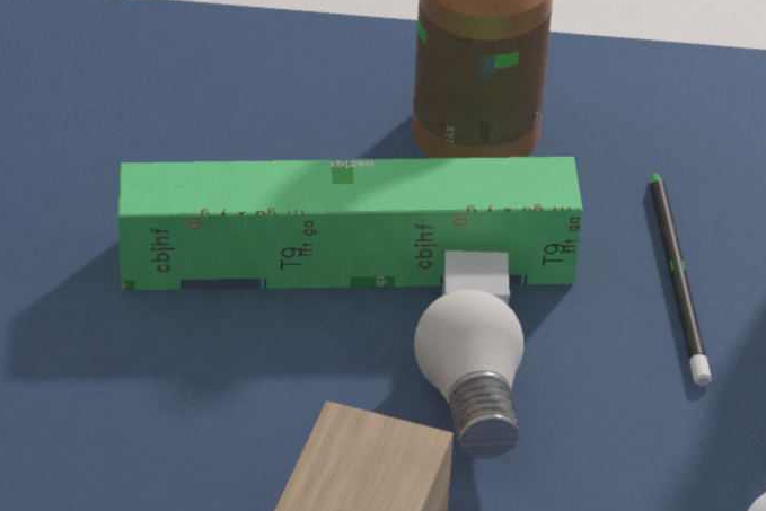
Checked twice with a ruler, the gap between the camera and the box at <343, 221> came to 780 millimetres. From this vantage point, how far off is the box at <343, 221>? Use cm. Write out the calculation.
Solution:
Depth ≈ 78.0 cm (given)
There's nothing to calculate: the depth is 78.0 cm.
